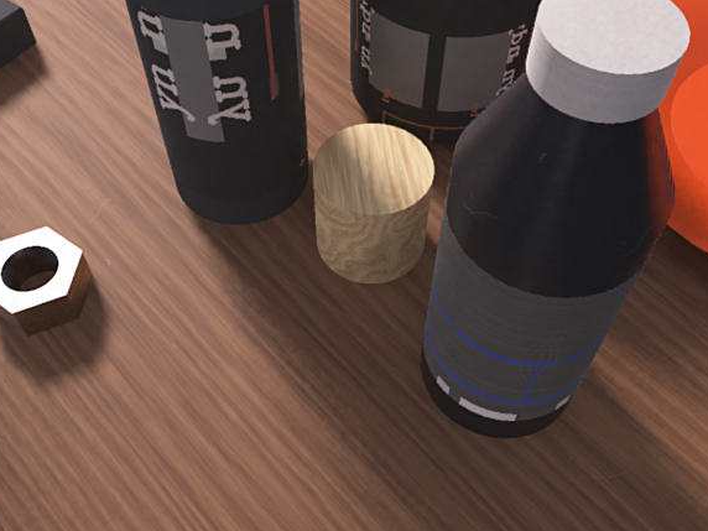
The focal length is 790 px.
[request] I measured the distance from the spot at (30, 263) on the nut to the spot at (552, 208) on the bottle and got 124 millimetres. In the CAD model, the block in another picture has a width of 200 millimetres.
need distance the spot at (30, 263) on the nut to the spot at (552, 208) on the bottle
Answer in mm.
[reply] 124 millimetres
